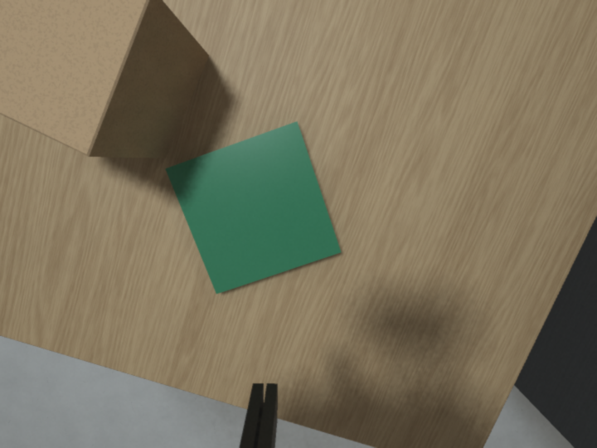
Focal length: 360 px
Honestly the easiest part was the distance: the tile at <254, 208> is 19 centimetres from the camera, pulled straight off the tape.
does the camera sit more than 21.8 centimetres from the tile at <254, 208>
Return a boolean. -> false
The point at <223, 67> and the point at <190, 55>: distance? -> 2.6 centimetres
